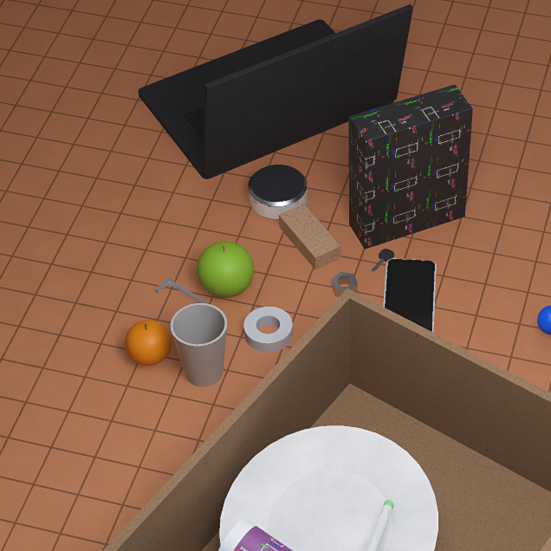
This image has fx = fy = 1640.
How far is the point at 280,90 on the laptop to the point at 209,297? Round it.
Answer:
about 0.3 m
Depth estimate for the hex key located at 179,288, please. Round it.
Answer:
about 2.3 m
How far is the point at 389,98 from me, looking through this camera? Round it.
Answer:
about 2.5 m
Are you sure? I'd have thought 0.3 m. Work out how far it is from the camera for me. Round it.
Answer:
about 2.5 m
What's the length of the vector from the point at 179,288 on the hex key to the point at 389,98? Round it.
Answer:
about 0.5 m
